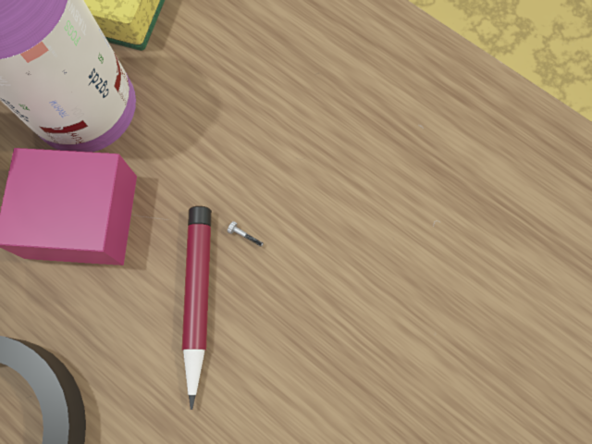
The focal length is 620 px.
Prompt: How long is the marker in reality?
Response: 109mm

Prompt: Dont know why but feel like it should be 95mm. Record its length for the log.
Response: 109mm

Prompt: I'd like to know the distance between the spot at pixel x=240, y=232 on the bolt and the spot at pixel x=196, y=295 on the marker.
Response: 44mm

